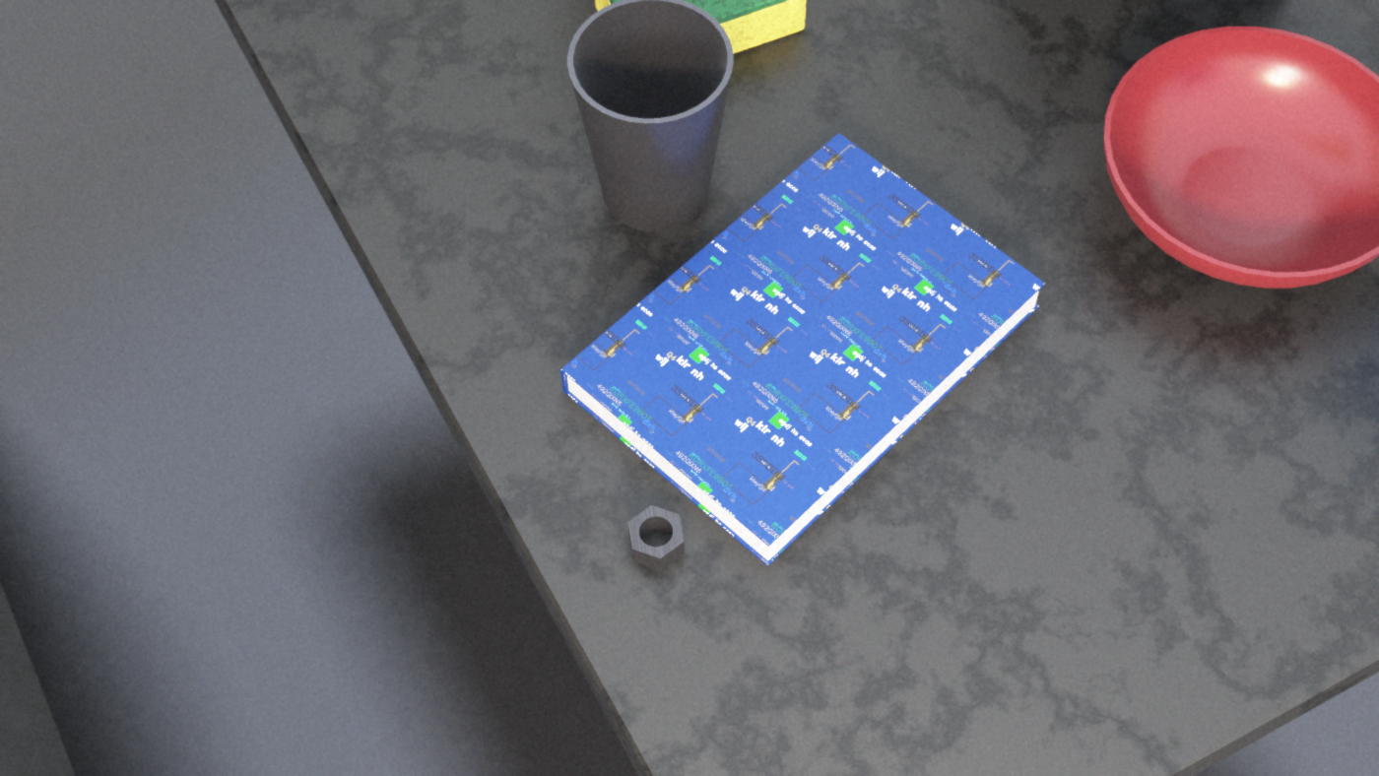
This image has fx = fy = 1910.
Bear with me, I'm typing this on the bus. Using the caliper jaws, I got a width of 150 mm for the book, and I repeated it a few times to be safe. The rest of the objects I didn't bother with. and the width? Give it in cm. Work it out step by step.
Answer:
Actual size: about 15.0 cm (from the question)
So the width is 15.0 cm.
